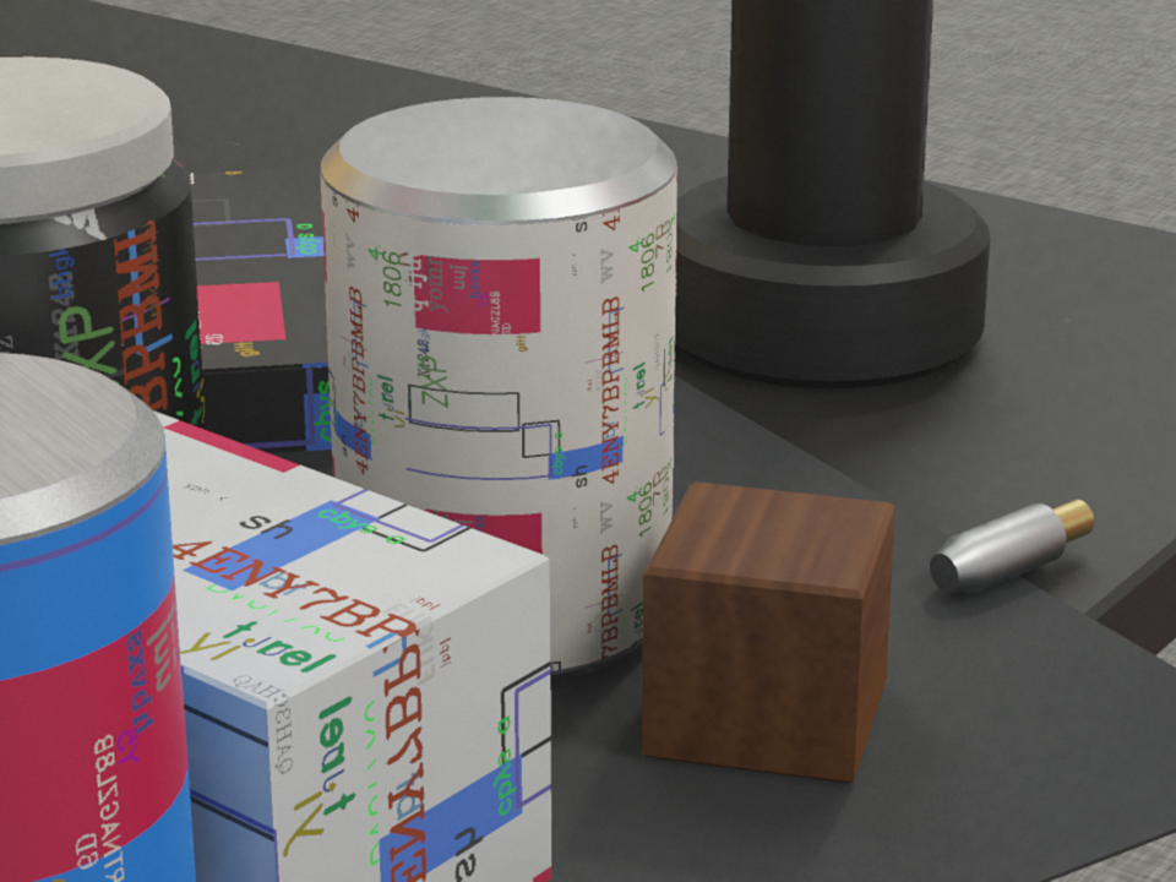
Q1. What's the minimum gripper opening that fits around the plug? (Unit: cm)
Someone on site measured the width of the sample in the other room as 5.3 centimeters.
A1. Close to 1.4 centimeters.

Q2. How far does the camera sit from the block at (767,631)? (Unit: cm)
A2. Looks like 53.1 centimeters.

